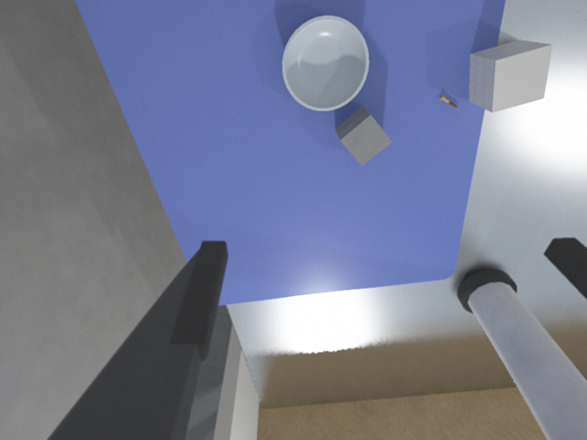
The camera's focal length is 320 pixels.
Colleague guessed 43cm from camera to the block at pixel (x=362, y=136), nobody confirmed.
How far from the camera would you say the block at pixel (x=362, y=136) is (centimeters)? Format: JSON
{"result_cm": 35.4}

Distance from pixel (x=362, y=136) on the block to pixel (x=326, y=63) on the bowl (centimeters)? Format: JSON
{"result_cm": 8.7}

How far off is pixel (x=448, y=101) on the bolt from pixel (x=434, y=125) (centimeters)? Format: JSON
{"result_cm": 3}

